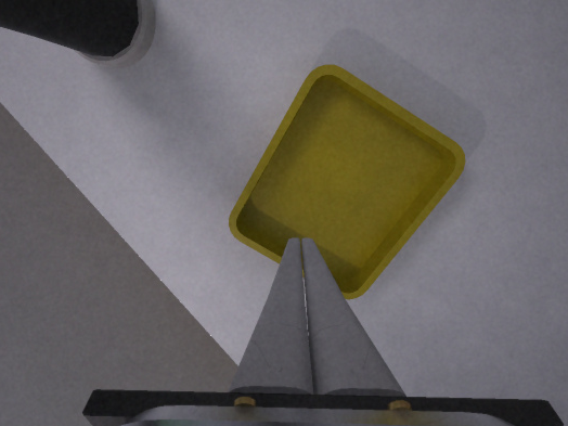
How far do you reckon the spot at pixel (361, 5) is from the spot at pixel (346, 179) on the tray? 0.156 m
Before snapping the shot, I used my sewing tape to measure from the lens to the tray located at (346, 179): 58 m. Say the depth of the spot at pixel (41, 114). 0.318 m
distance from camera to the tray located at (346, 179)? It looks closer to 0.317 m, so I'd double-check that 58 m.
